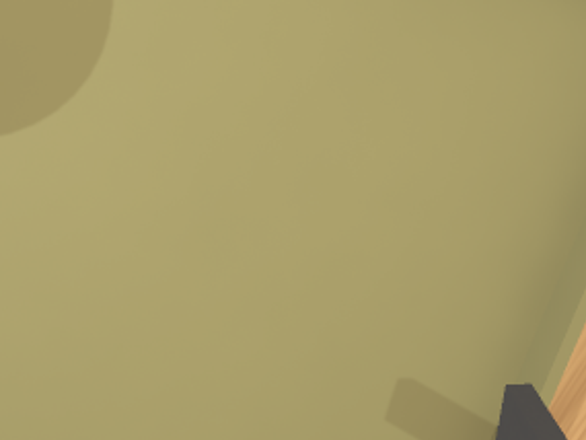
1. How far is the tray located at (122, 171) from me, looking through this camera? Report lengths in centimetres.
About 21.3 cm
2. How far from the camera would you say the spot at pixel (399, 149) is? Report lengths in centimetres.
About 23.1 cm
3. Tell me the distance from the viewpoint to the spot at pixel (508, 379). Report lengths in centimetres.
About 26.2 cm
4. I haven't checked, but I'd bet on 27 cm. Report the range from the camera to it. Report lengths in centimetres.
About 26.2 cm
